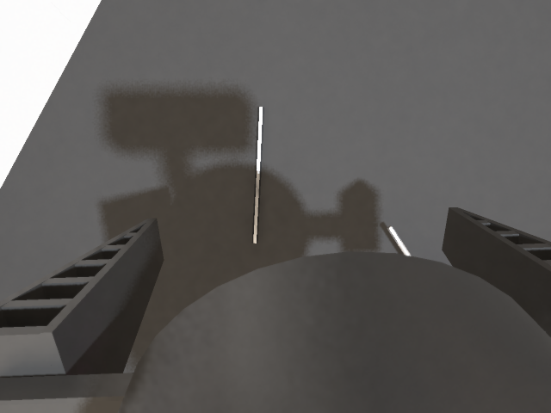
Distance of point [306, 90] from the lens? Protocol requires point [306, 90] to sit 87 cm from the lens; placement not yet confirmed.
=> 20.4 cm
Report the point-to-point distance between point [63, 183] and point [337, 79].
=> 16.1 cm
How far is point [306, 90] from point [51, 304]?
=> 16.4 cm
